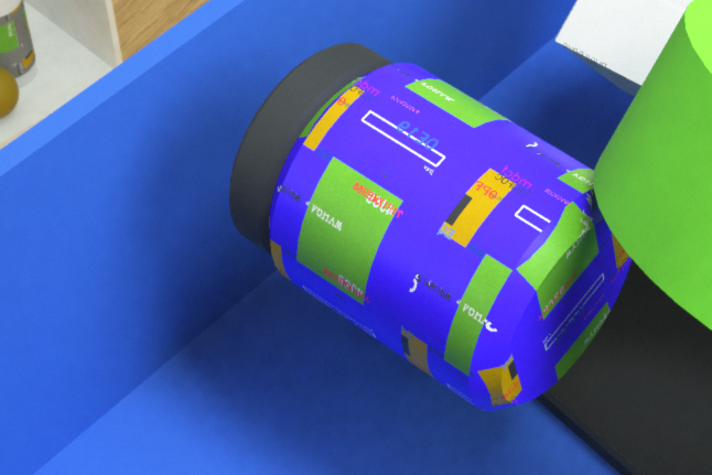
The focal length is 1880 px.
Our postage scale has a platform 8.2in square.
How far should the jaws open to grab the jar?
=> 2.7in
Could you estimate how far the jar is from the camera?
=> 18.8in
